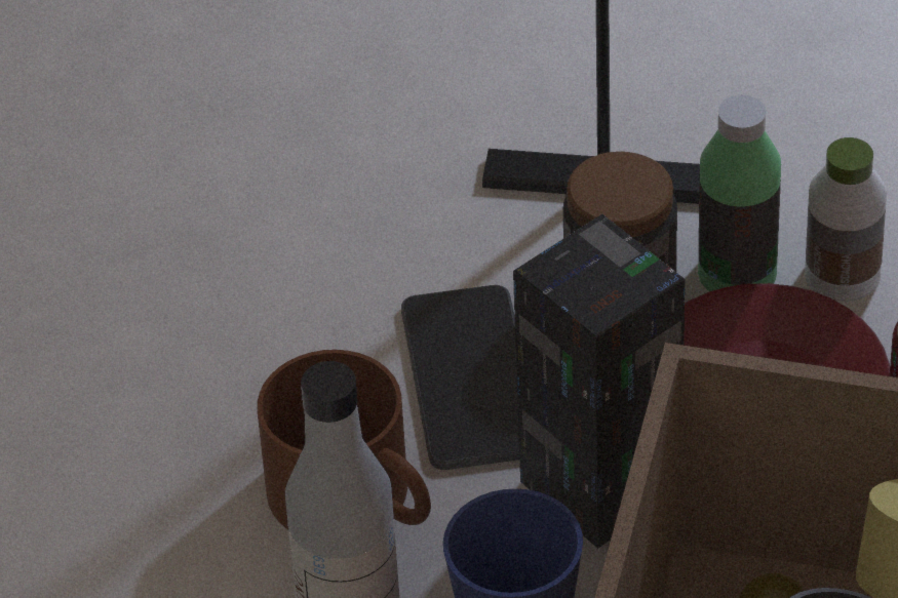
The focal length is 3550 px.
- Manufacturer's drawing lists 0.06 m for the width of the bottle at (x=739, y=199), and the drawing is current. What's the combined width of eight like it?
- 0.48 m
